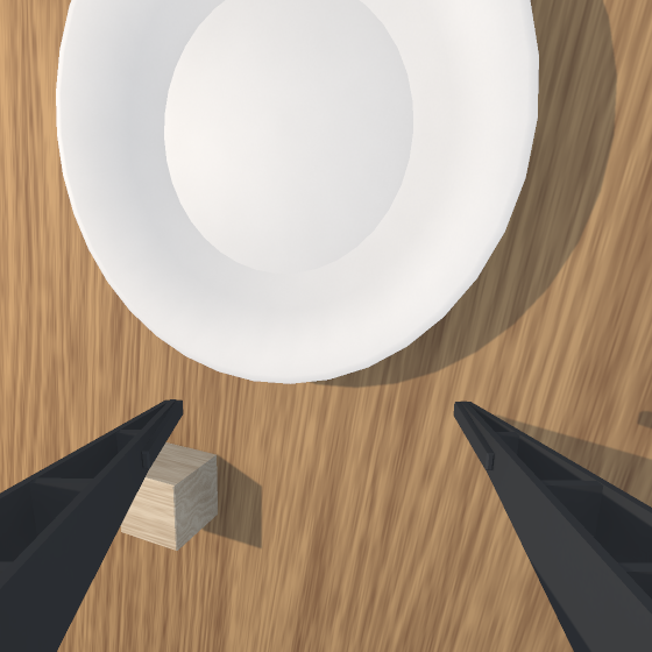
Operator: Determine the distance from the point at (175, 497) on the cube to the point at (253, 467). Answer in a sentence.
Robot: A straight line from the point at (175, 497) on the cube to the point at (253, 467) would be 3.9 centimeters long.
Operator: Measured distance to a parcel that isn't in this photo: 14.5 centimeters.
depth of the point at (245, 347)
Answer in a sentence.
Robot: In camera coordinates, the point at (245, 347) has a depth of 21.9 centimeters.
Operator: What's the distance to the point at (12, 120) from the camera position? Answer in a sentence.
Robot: Measured from the camera, the point at (12, 120) is 27 centimeters away.
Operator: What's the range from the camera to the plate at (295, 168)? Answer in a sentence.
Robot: In camera coordinates, the plate at (295, 168) has a depth of 21 centimeters.
